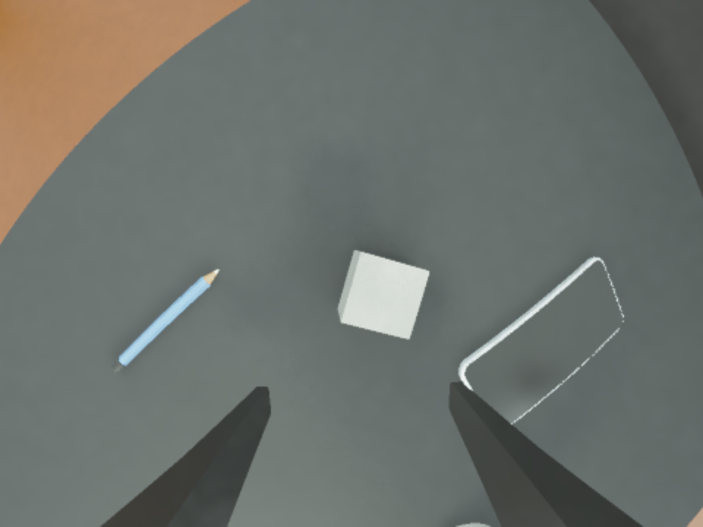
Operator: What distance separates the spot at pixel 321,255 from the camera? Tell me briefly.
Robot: Close to 24.9 cm.
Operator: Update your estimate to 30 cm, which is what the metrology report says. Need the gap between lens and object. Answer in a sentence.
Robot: It's 30 cm, as stated.
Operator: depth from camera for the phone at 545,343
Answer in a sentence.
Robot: It's 31.2 cm away.
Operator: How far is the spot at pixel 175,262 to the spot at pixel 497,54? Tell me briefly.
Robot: Straight line: 35.8 cm.
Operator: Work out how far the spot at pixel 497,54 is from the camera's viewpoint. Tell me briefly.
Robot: Depth: 30.1 cm.
